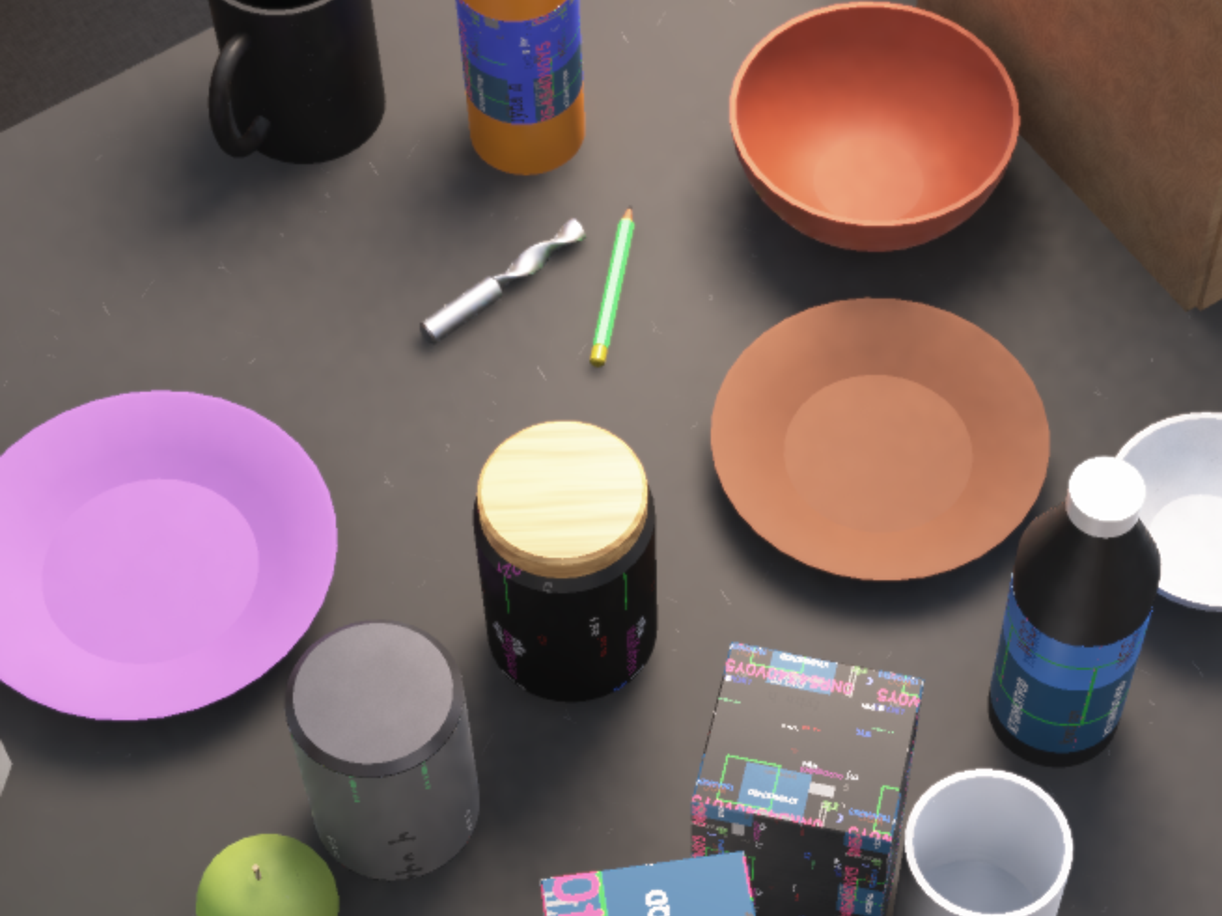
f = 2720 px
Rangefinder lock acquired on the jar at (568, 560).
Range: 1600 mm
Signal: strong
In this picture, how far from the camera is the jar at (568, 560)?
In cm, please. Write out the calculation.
Depth = 160.0 cm (as stated)
So the depth is 160.0 cm.
